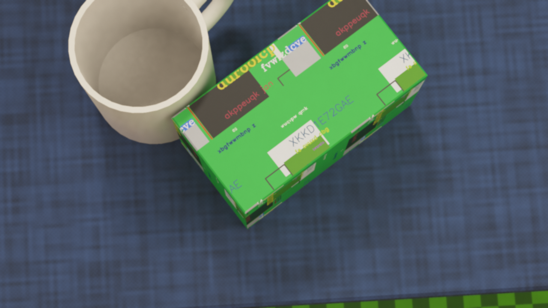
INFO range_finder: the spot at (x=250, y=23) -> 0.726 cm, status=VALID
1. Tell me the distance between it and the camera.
It looks closer to 0.726 metres, so I'd double-check that 0.726 cm.
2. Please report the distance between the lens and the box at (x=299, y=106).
0.636 metres.
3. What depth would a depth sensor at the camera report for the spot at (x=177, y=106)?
Looks like 0.634 metres.
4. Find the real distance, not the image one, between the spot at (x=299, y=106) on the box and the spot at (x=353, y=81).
My estimate is 0.031 metres.
